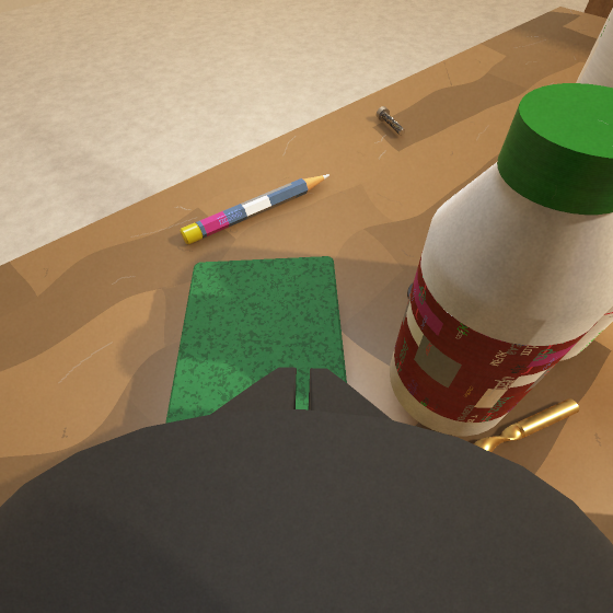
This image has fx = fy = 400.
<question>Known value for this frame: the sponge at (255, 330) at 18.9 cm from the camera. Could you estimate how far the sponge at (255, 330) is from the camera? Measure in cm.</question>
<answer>18.9 cm.</answer>
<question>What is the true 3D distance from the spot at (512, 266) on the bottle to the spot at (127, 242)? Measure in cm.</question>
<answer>24.2 cm.</answer>
